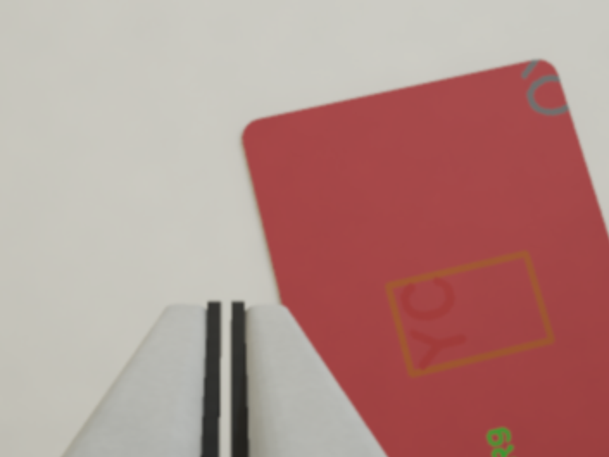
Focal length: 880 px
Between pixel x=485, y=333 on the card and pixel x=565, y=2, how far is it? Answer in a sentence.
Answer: From pixel x=485, y=333 on the card to pixel x=565, y=2 it is 2.3 inches.
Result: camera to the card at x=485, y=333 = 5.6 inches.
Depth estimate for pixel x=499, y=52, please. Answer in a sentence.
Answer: The depth of pixel x=499, y=52 is 5.9 inches.
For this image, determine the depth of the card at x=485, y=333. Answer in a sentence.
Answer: Seen from the camera, the card at x=485, y=333 lies at a depth of 5.6 inches.
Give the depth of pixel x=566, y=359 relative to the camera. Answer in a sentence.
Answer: Relative to the camera, pixel x=566, y=359 sits at a depth of 5.6 inches.
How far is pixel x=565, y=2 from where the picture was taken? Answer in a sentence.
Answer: The depth of pixel x=565, y=2 is 6.1 inches.
